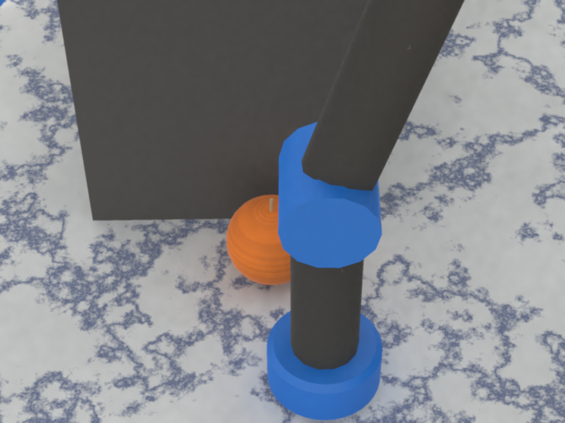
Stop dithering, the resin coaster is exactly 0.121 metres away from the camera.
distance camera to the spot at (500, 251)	0.877 metres.
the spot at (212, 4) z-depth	0.766 metres.
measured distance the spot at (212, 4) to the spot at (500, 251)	0.269 metres.
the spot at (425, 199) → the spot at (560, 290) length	0.12 metres.
